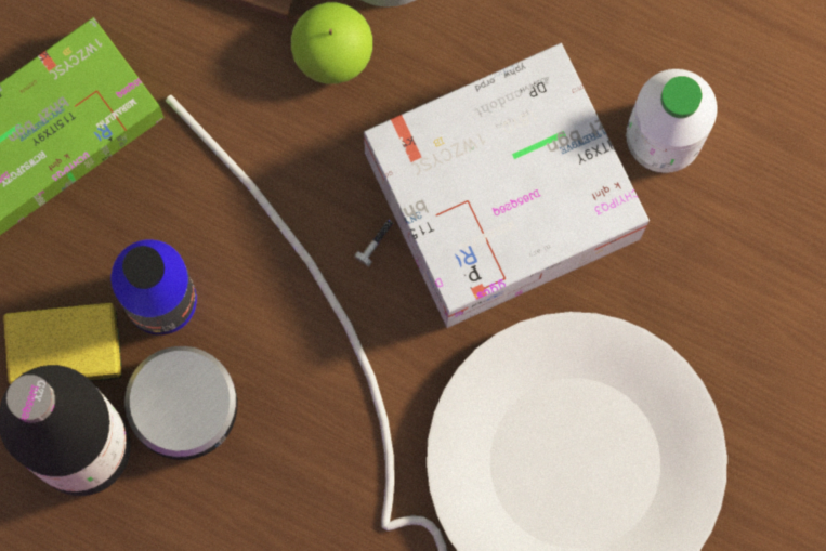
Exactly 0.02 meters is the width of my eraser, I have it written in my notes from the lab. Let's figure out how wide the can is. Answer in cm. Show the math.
Depth ~ 201.4 cm
Edge pixels: (126, 403), (236, 403)
Span in the image = 236 - 126 = 110 px
Focal length ~ 2630 px
Actual span = depth * span in the image / focal length = 201.4 * 110 / 2630 = 8.4 cm
